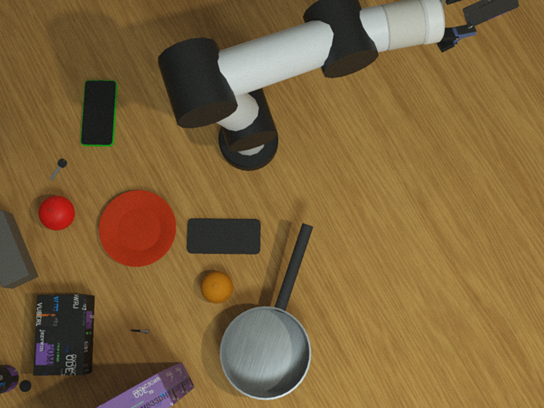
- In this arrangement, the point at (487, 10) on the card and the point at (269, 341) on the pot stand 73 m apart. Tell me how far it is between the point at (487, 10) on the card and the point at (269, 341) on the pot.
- 73 m can't be right. It looks like about 73.2 centimeters.
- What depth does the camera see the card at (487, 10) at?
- 107.4 centimeters
